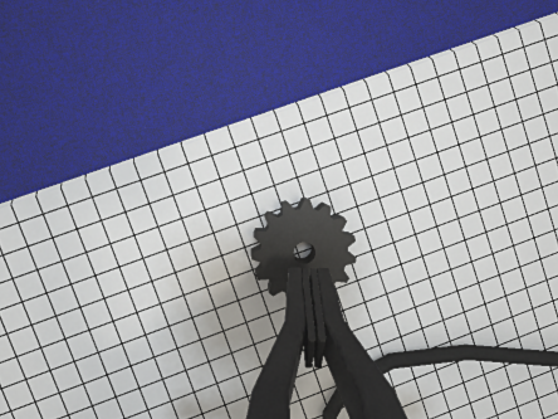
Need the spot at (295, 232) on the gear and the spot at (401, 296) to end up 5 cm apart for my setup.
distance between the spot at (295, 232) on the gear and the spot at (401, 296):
6 cm
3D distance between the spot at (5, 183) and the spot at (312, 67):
84 cm
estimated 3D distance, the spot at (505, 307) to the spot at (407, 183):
7 cm
